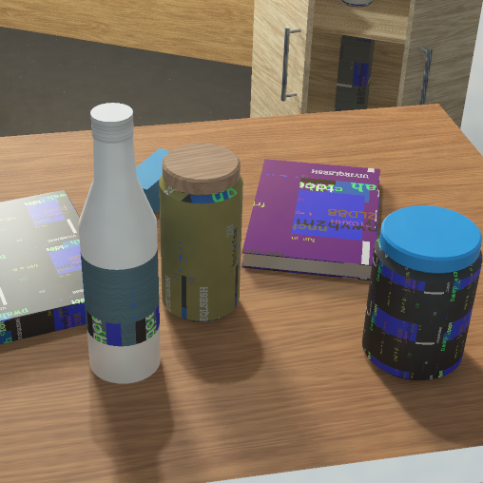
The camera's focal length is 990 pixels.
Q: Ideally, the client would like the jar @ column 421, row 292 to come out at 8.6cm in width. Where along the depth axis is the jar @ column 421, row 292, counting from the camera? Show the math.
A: True size: about 8.2 cm
Edges: (369, 284), (474, 301)
Size in the image = sqrt((474 - 369)^2 + (301 - 284)^2) = 106 px
Distance from the camera = focal length * true size / size in the image = 990 * 8.2 / 106 = 76.6 cm
